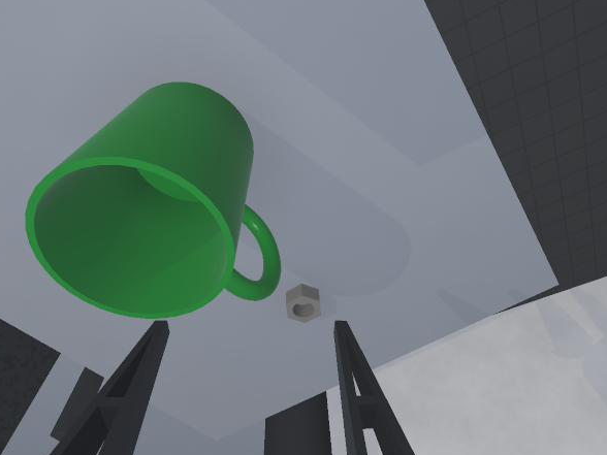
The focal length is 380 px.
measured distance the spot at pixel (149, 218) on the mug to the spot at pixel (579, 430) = 56 cm
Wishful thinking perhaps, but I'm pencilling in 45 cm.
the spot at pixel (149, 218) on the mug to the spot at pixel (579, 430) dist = 56 cm
